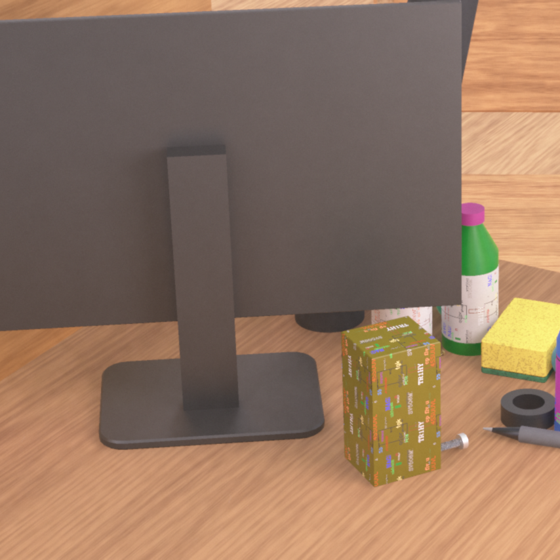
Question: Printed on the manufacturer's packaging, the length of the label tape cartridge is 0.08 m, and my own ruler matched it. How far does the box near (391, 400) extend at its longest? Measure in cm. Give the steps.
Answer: Distance from the camera ≈ 193.5 cm
Opposite edges: (390, 320), (394, 481)
Apparent size = √((394 - 390)² + (481 - 320)²) = 161 px
Focal length ≈ 2070 px
True size = distance from the camera · apparent size / focal length = 193.5 · 161 / 2070 = 15.1 cm
